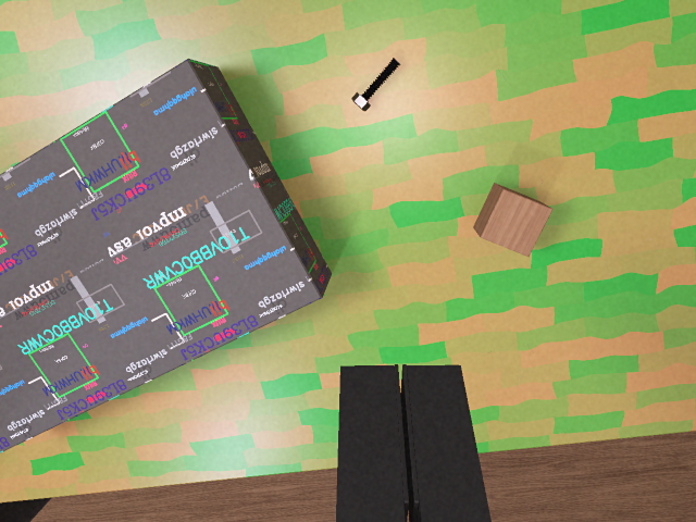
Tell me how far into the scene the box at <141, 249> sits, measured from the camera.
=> The depth is 285 millimeters.
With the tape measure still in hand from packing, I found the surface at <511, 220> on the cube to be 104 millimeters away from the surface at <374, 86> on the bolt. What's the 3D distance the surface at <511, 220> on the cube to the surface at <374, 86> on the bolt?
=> I'll go with the given 104 millimeters.
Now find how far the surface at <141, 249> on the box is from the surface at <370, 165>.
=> Straight line: 135 millimeters.
